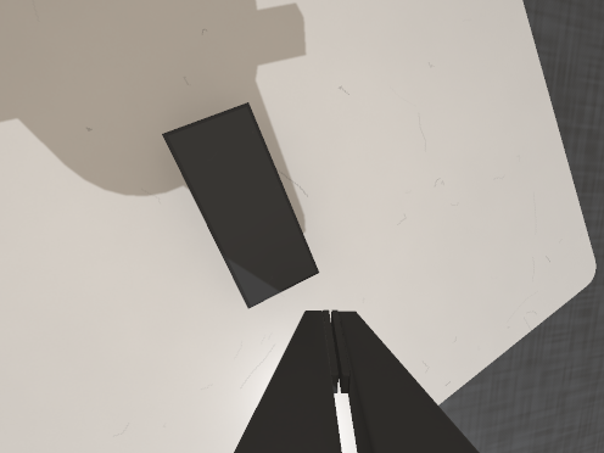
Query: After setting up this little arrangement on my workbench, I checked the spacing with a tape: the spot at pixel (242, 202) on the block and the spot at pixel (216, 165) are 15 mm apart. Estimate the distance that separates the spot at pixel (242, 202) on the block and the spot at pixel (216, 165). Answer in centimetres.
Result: 1.5 cm
